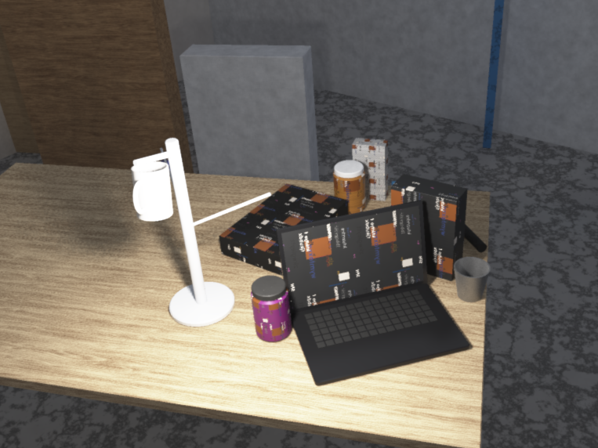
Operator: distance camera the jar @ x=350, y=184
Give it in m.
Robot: 1.78 meters
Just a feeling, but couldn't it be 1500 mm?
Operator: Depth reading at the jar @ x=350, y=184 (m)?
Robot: 1.78 meters
